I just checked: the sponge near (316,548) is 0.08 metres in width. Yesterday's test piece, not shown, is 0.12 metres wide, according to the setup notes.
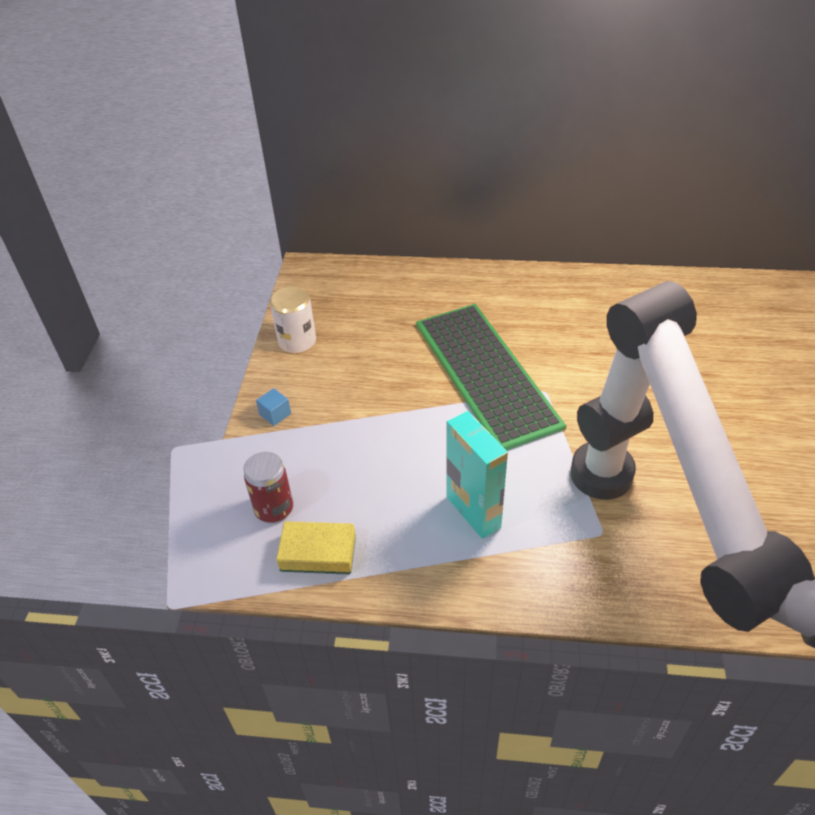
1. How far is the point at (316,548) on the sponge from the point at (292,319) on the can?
0.49 metres
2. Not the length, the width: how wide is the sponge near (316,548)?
0.08 metres
